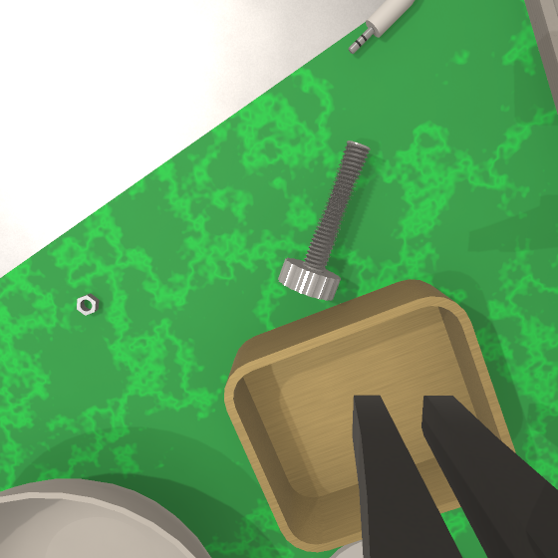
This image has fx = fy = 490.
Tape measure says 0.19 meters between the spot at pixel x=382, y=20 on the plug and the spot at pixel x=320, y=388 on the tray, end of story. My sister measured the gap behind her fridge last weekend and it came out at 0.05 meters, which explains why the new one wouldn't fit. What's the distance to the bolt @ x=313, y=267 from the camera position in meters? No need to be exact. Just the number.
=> 0.24
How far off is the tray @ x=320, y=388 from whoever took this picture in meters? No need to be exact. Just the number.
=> 0.27
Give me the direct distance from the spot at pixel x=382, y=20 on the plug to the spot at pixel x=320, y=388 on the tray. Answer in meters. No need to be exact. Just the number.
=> 0.19
